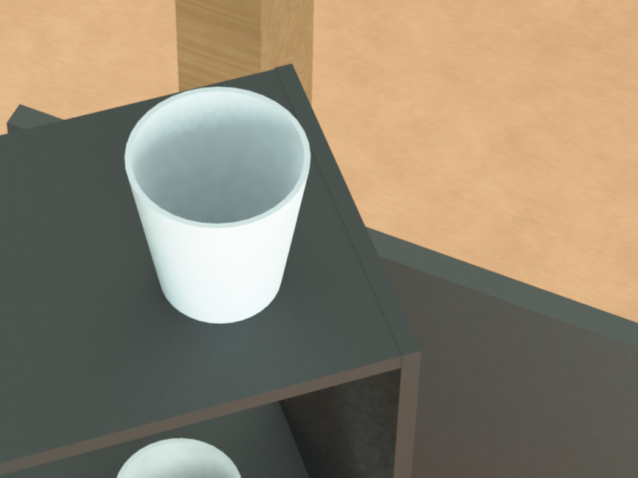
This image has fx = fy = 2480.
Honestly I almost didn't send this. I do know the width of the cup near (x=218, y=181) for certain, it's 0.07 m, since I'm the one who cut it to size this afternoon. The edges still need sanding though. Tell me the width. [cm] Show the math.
True size ≈ 7.0 cm, as given
Answer: 7.0 cm
